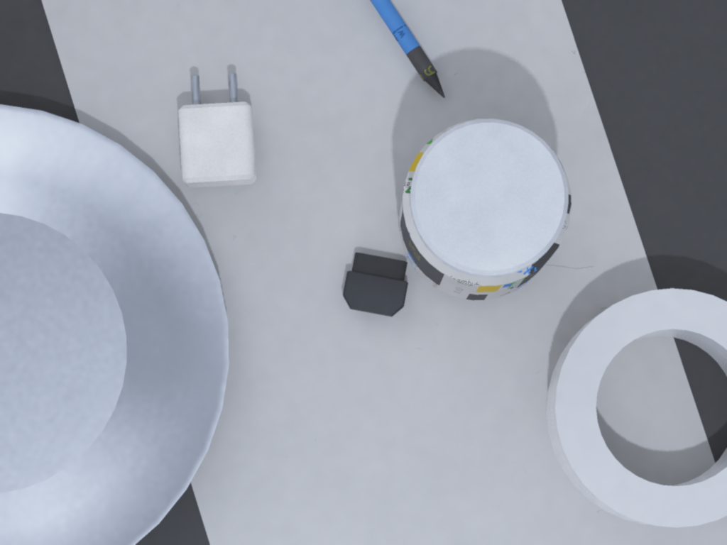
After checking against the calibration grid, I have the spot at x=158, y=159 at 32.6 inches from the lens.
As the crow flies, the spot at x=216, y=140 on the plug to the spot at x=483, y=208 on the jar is 4.6 inches.
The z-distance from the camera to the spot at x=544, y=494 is 32.2 inches.
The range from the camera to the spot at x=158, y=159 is 32.6 inches.
